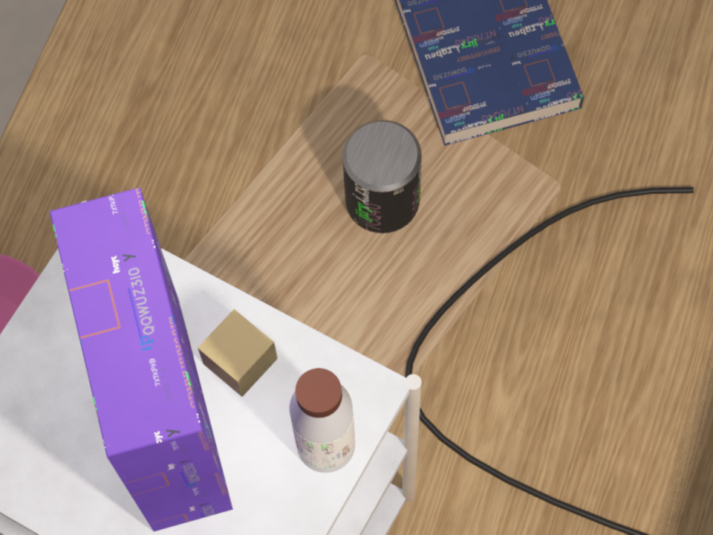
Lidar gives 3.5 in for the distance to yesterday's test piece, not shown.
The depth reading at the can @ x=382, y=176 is 60.5 in.
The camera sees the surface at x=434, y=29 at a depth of 66.4 in.
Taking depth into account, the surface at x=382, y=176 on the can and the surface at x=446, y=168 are 5.5 in apart.
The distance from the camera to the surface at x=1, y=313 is 63.4 in.
